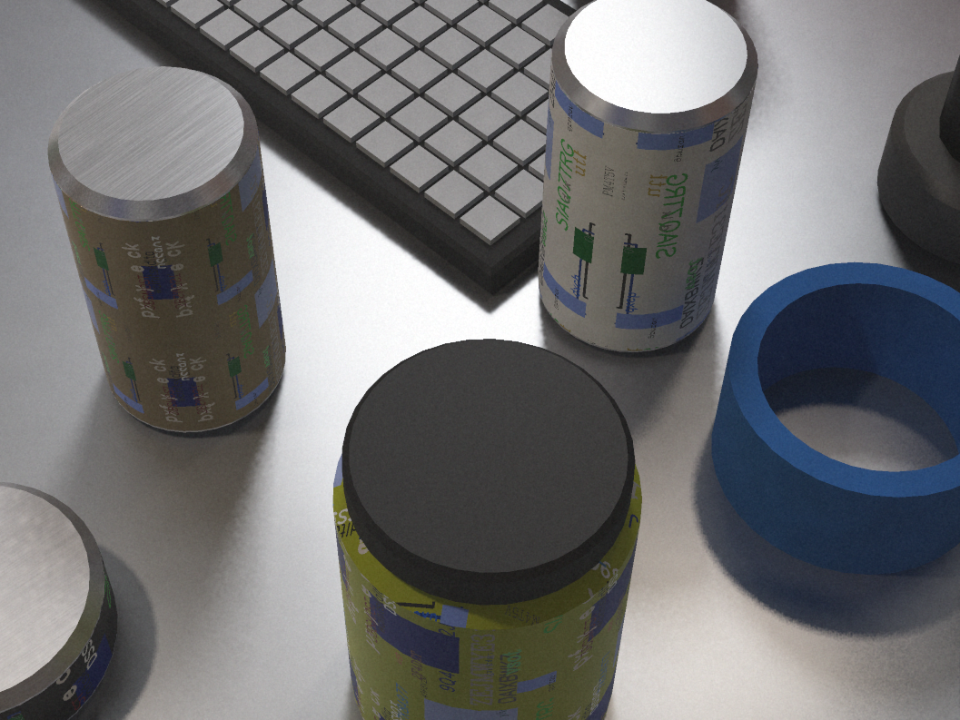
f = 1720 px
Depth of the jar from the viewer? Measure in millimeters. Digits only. 434
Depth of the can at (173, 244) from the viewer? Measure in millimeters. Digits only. 529
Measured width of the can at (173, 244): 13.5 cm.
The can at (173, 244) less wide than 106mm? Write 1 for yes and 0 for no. 0
